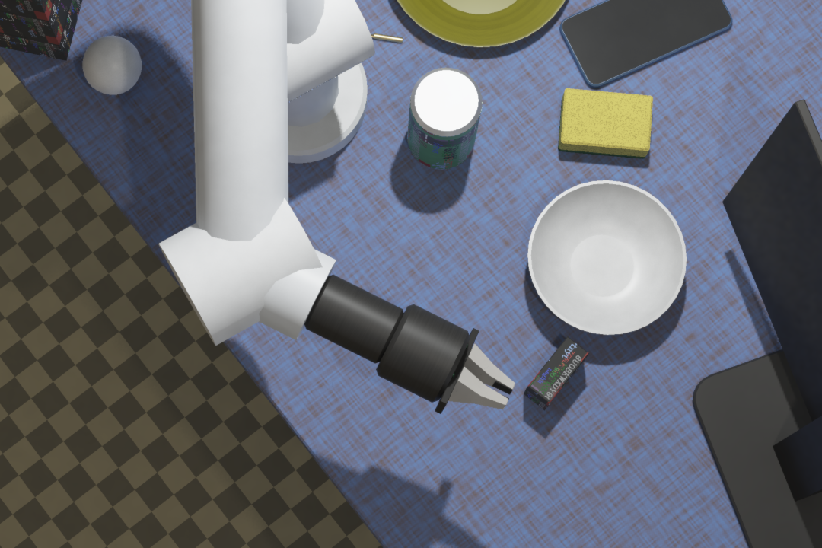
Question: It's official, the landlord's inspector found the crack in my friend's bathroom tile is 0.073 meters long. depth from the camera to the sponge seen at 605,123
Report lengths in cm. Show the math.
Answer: Real size ≈ 8.7 cm
Edges: (560, 119), (650, 127)
Size in pixels = √((650 - 560)² + (127 - 119)²) = 90 px
Focal length ≈ 1960 px
Depth = focal length · real size / size in pixels = 1960 · 8.7 / 90 = 189.5 cm
